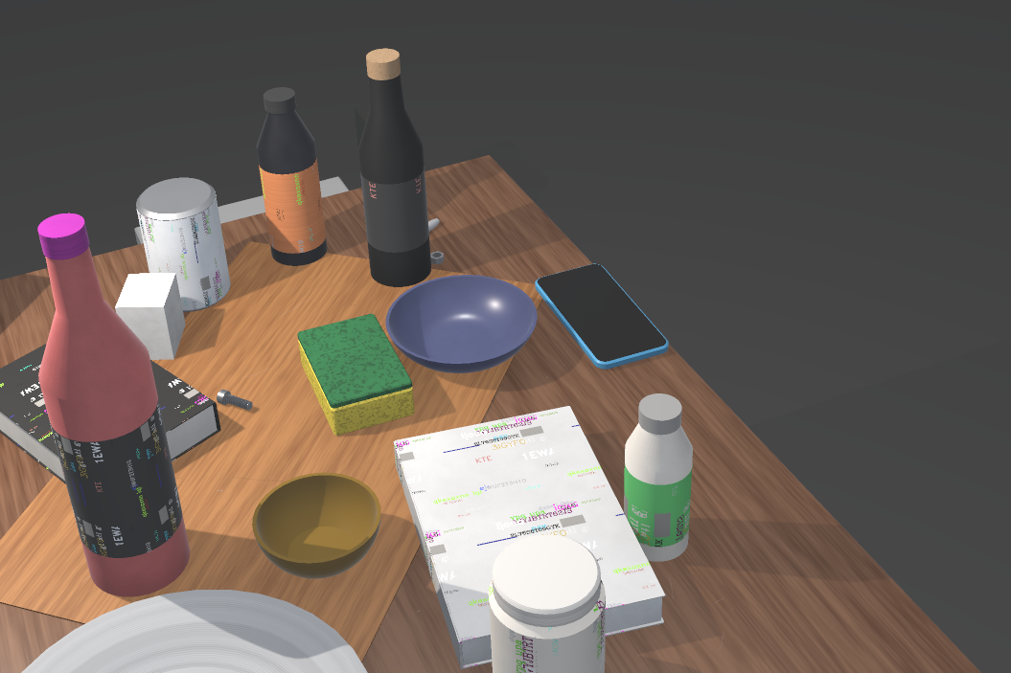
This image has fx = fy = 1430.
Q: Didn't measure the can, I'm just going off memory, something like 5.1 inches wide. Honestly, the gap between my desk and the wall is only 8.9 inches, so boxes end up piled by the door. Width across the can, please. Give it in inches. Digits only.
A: 2.8
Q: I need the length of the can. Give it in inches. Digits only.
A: 5
